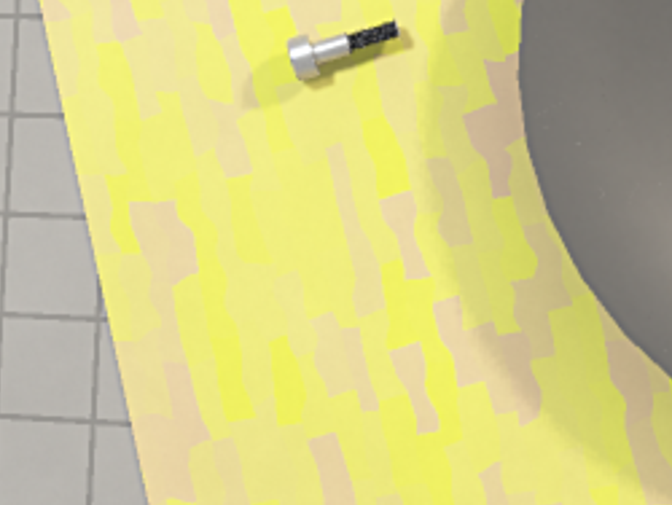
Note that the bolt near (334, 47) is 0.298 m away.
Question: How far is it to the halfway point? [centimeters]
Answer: 14.9 cm.

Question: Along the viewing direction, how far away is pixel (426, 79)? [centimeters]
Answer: 30.6 cm.

